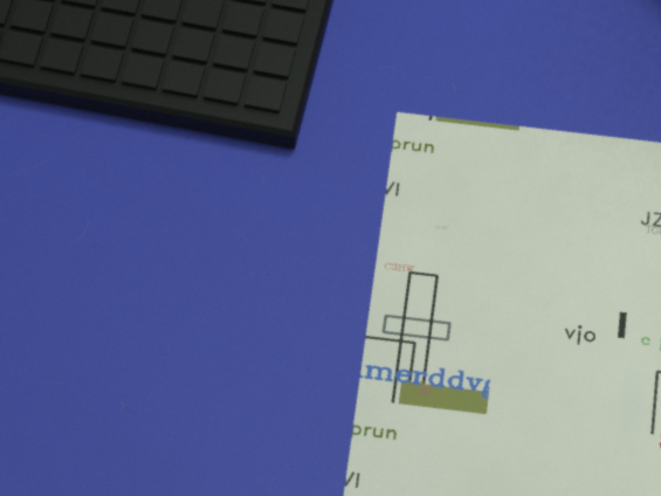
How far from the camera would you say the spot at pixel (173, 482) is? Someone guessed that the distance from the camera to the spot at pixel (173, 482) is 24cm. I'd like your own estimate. About 133cm
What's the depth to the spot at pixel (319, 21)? About 144cm
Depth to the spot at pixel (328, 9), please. About 144cm
